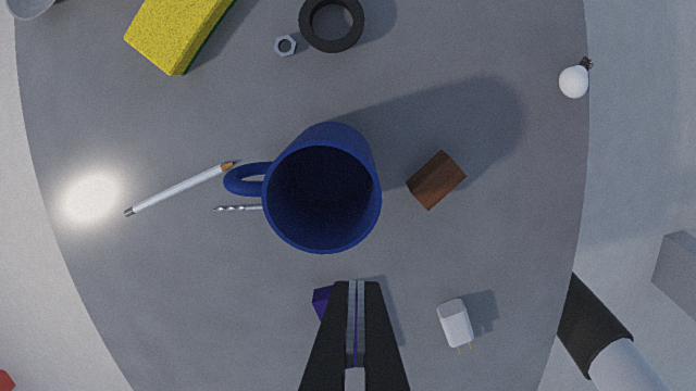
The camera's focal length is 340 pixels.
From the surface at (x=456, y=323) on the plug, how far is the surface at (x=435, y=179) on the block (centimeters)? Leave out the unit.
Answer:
14.6
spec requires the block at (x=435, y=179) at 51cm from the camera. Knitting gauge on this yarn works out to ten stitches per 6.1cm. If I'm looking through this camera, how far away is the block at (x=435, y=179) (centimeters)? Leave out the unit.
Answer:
25.3
